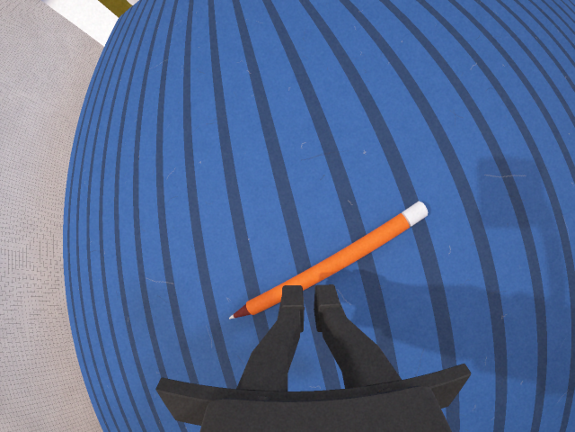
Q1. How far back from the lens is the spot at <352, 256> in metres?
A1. 0.136 m

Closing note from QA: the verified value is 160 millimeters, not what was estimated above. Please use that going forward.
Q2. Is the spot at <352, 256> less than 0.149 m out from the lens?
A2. no

